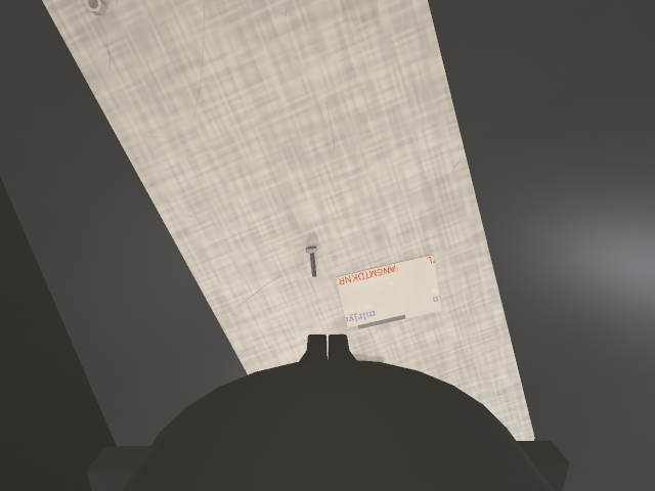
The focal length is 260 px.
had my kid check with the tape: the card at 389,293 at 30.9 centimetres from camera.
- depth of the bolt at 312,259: 28.9 centimetres.
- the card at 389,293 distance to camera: 30.9 centimetres.
